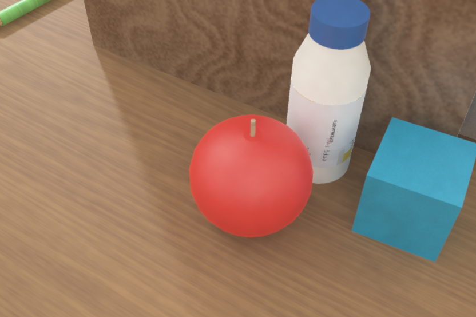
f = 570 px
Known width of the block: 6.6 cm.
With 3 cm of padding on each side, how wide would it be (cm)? 12.6
